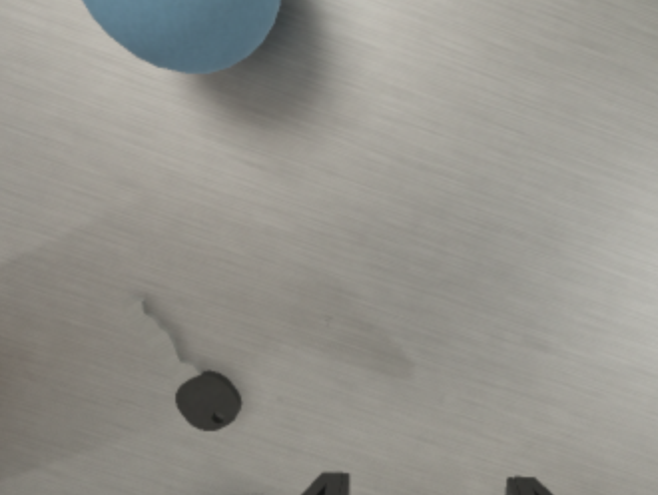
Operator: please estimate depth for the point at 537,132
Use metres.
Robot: approx. 0.12 meters
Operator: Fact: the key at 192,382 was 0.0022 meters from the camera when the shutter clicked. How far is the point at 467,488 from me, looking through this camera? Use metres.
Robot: approx. 0.15 meters
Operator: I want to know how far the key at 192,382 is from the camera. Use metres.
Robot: About 0.15 meters, going by the photo. Is 0.0022 meters a typo?
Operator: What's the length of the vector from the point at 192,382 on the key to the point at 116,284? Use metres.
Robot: approx. 0.04 meters
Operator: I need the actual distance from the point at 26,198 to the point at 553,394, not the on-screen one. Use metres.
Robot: approx. 0.16 meters
